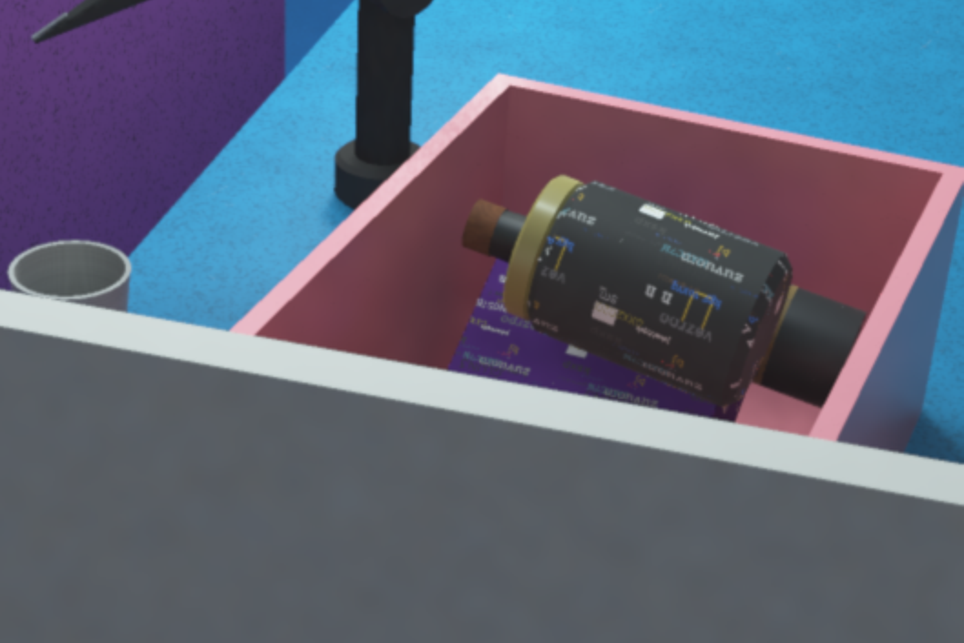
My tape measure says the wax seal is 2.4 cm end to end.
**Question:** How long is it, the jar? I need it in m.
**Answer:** 0.145 metres

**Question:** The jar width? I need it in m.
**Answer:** 0.087 metres

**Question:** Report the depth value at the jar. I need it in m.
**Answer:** 1.066 metres

